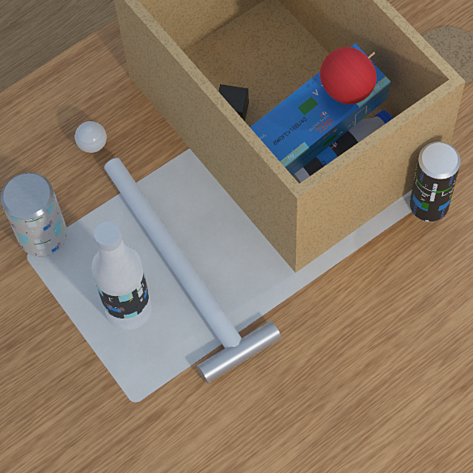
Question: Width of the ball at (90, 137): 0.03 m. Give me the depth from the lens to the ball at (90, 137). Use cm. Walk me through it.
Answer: Physical span = 3.0 cm (from the question)
Opposite edges: (75, 137), (106, 137)
Span in pixels = 106 - 75 = 31 px
Focal length ≈ 1310 px
Distance from the camera = focal length * physical span / span in pixels = 1310 * 3.0 / 31 = 126.8 cm
